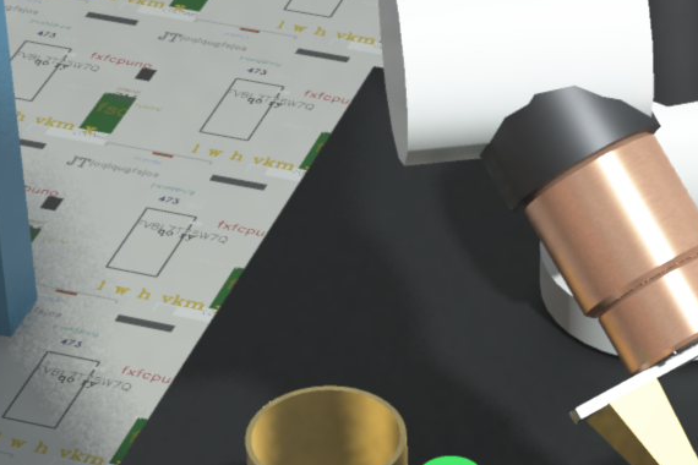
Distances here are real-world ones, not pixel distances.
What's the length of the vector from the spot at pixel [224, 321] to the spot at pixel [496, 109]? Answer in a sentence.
I'd say 0.37 metres.
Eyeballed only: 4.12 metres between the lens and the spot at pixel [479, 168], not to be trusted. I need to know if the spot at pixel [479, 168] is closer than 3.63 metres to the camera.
Yep.
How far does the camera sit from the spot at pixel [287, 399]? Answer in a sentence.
It's roughly 1.75 metres from the lens.
